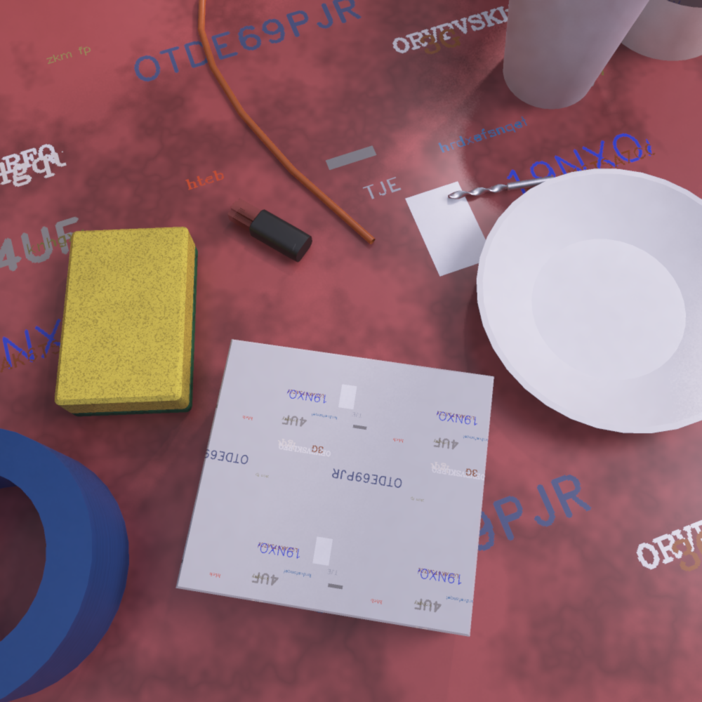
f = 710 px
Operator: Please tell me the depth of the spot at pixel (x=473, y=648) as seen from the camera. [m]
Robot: approximately 0.315 m
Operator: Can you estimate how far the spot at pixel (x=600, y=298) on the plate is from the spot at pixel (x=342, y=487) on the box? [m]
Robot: approximately 0.171 m
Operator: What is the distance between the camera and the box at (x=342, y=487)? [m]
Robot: approximately 0.296 m
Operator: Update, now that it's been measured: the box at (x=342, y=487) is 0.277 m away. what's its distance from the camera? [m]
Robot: 0.277 m
